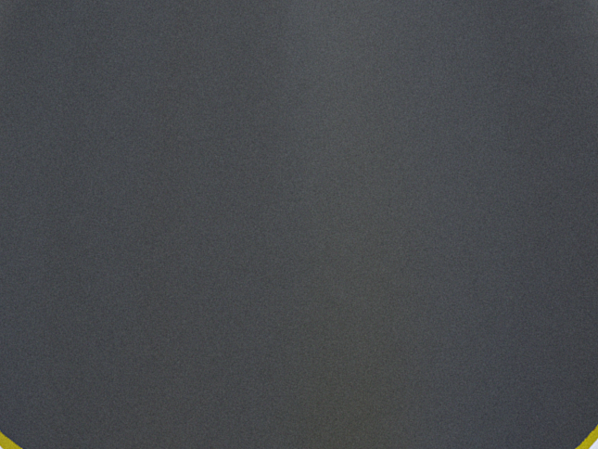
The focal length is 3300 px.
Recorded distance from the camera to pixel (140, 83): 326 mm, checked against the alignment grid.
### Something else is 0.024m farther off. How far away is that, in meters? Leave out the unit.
0.35

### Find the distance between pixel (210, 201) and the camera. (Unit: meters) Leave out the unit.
0.325

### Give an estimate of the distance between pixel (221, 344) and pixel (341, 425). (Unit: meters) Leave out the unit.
0.015

